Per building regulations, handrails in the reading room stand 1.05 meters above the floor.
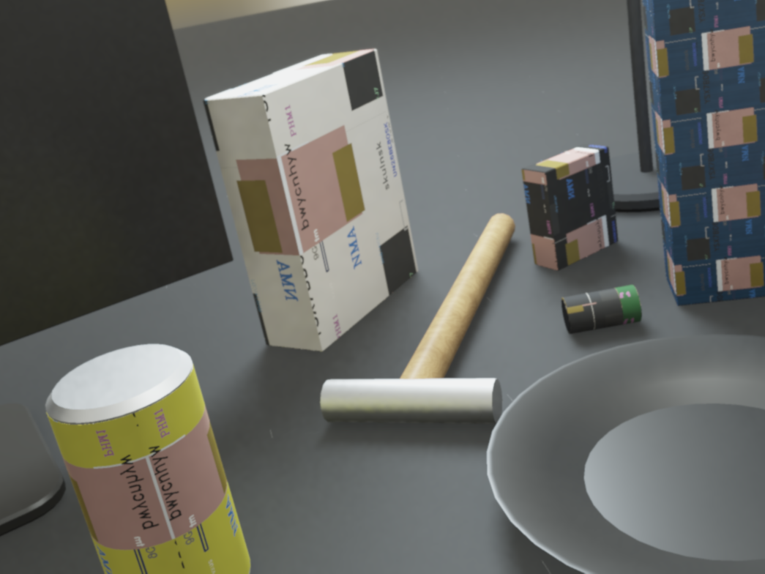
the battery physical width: 0.025 meters
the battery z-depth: 0.597 meters
